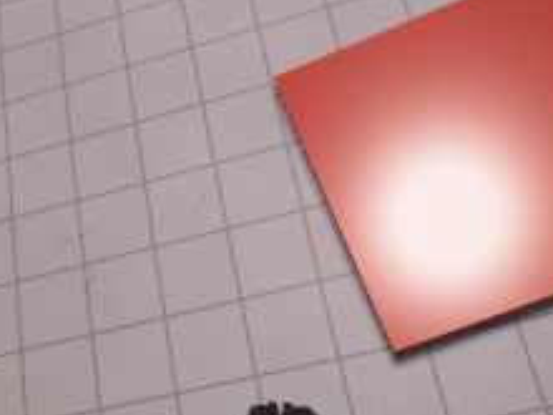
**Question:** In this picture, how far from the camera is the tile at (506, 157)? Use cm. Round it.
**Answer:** 23cm

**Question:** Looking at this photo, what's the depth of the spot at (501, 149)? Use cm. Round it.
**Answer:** 23cm

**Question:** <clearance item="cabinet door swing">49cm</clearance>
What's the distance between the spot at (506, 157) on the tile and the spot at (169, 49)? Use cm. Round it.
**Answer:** 11cm

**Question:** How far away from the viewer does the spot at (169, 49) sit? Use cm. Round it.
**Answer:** 27cm

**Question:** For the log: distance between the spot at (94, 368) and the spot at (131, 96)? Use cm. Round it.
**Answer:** 9cm

